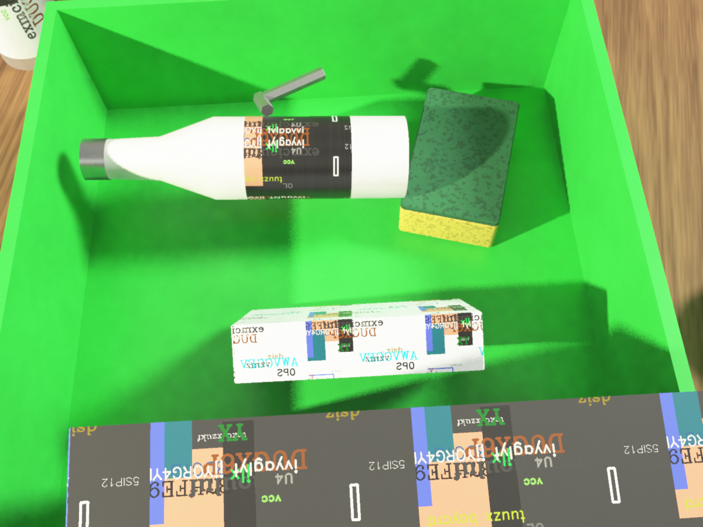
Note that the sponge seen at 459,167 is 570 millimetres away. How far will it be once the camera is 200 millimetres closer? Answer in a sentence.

It works out to 370 millimetres.

